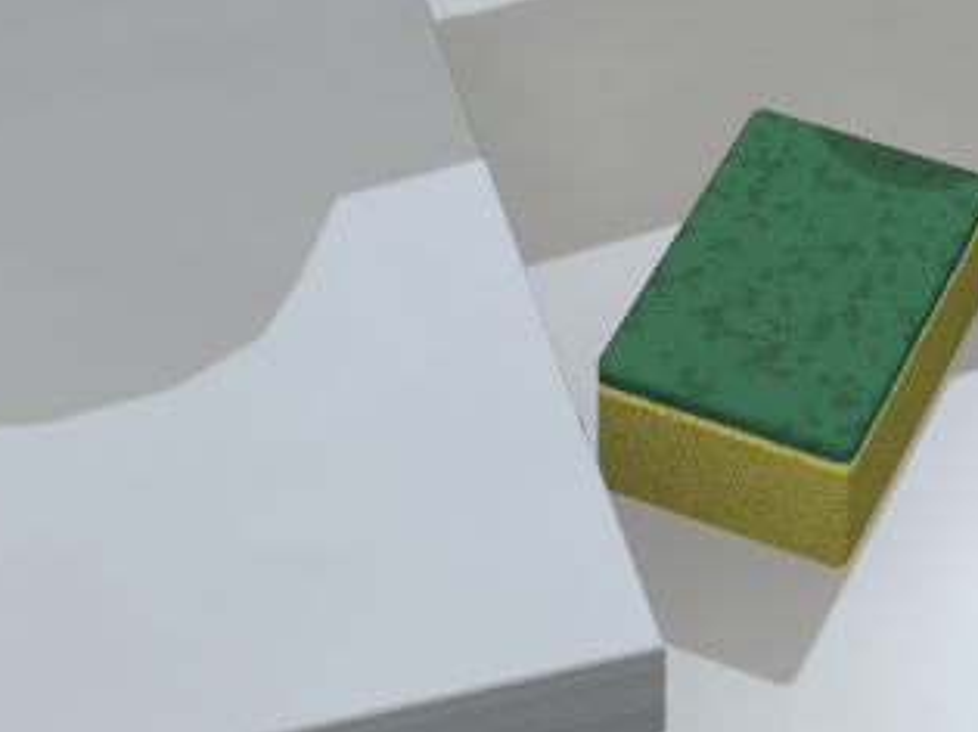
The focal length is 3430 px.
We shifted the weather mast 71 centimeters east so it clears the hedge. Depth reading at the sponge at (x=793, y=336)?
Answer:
Around 73.8 centimeters.
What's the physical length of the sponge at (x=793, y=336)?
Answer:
I'd put the sponge at (x=793, y=336) at 9.7 centimeters.
